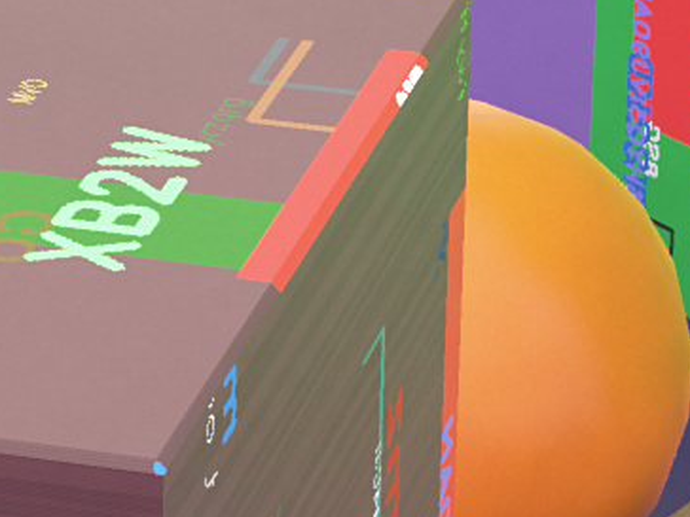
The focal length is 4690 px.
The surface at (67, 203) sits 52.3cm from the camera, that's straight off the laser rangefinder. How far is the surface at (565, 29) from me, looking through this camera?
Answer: Approx. 120.2cm.
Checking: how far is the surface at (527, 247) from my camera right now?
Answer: Approx. 85.4cm.
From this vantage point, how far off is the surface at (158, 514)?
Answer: Approx. 46.6cm.
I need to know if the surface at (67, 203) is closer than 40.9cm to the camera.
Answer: No.
